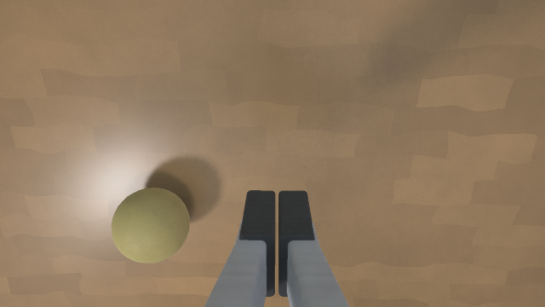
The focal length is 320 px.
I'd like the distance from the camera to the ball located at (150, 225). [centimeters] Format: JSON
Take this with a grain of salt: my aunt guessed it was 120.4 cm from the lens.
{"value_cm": 16.9}
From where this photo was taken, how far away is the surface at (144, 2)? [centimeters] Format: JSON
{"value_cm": 16.8}
